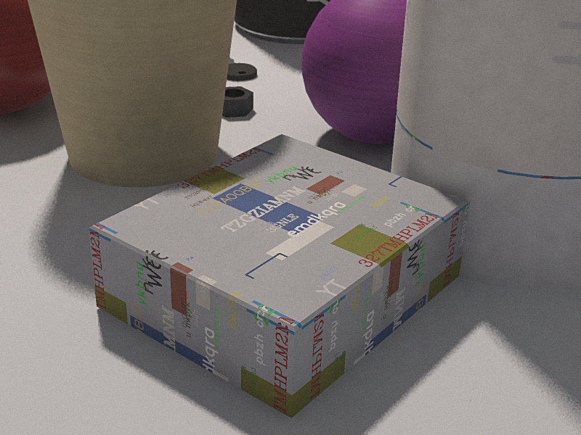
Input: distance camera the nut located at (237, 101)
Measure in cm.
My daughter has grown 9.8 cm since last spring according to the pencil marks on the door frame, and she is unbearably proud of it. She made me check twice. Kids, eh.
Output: About 39.1 cm.
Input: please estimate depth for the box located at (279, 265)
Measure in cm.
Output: About 23.4 cm.
